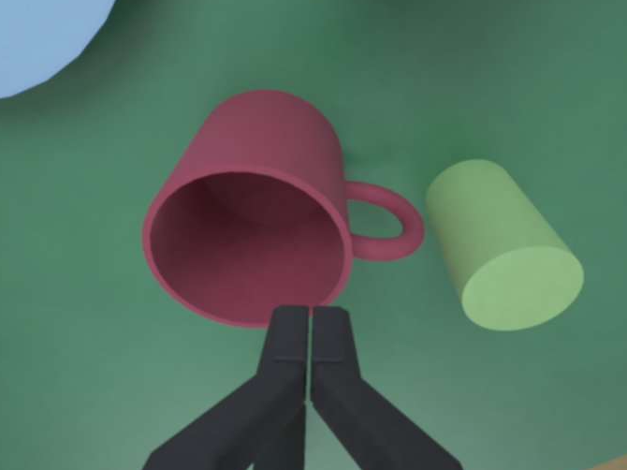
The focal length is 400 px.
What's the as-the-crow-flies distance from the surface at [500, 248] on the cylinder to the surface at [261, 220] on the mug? 133 millimeters
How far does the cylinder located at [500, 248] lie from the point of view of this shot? 161 millimeters
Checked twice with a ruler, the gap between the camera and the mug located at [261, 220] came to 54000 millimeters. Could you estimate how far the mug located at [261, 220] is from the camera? About 239 millimeters, going by the photo. Is 54000 millimeters a typo?
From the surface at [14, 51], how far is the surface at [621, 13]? 264 millimeters
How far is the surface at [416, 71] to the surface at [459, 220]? 74 millimeters
